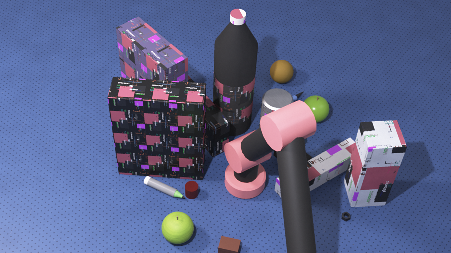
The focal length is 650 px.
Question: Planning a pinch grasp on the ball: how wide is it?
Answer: Somewhere near 0.06 meters.

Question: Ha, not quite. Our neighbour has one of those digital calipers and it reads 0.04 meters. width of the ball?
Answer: 0.04 meters

